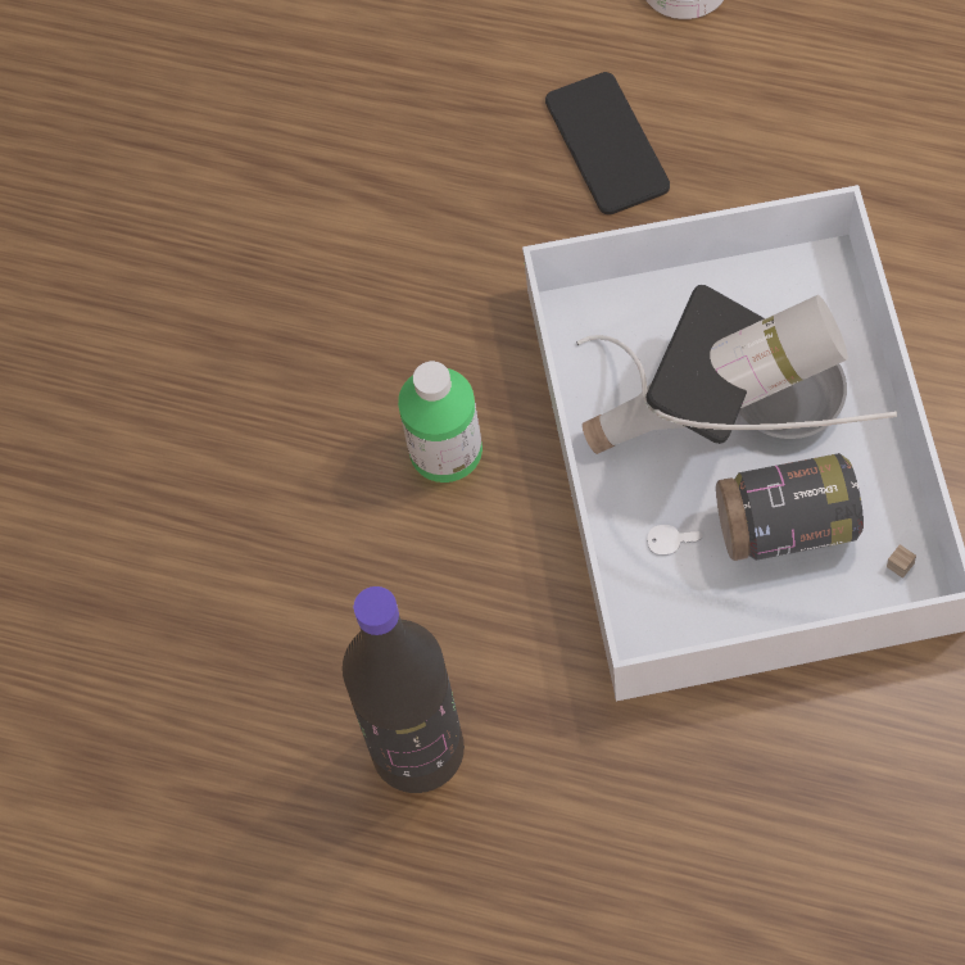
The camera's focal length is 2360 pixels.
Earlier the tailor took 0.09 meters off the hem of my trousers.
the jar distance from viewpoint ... 1.94 meters.
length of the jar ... 0.12 meters.
